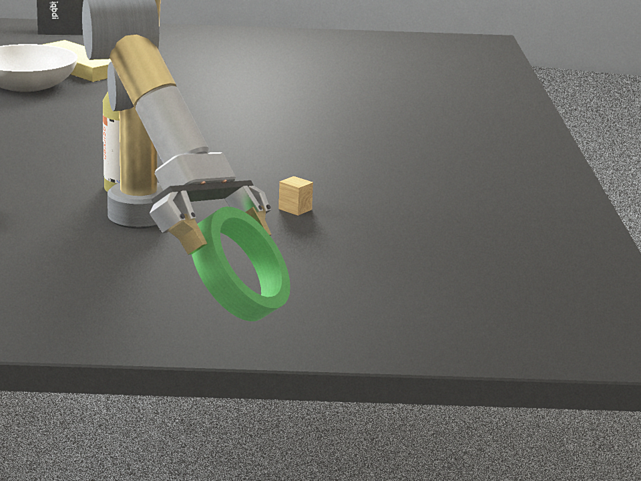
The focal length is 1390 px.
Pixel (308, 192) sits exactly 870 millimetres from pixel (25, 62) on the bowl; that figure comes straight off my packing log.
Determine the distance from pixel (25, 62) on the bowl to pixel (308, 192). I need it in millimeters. No need to estimate: it's 870 millimetres.
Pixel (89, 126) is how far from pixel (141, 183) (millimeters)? 470 millimetres
